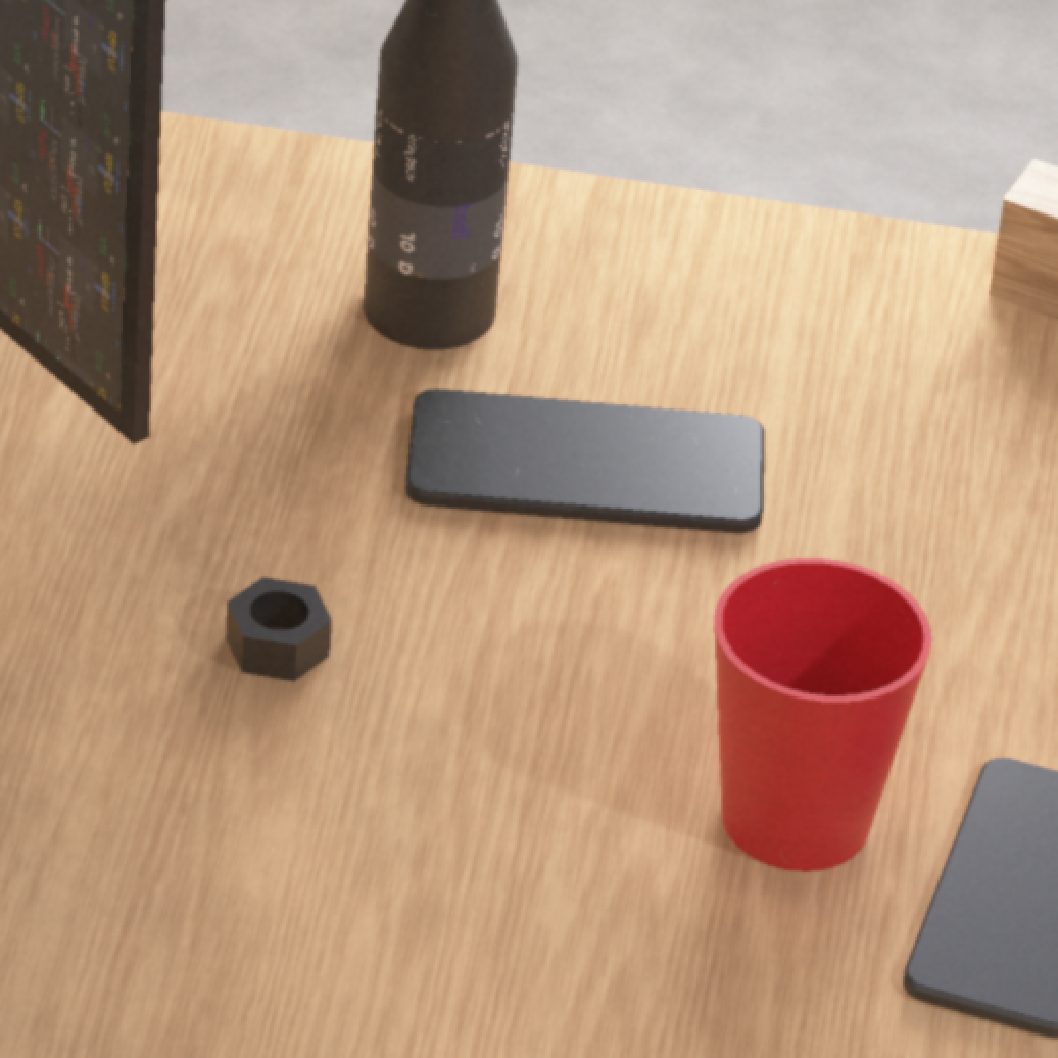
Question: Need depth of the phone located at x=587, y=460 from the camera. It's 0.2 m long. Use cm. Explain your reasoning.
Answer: Physical span ~ 20.0 cm (from the question)
Edges: (408, 445), (762, 476)
Span in pixels = sqrt((762 - 408)**2 + (476 - 445)**2) = 355 px
Focal length ~ 5390 px
Depth = focal length * physical span / span in pixels = 5390 * 20.0 / 355 = 303.7 cm
